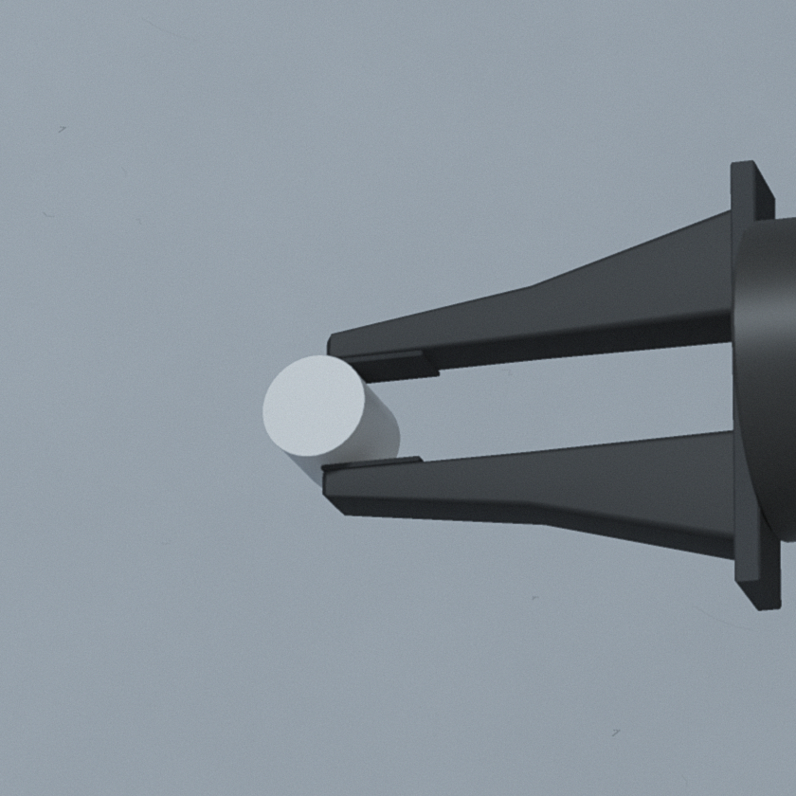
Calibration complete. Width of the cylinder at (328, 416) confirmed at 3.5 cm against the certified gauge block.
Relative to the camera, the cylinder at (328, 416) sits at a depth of 109.2 cm.
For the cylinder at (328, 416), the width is 3.5 cm.
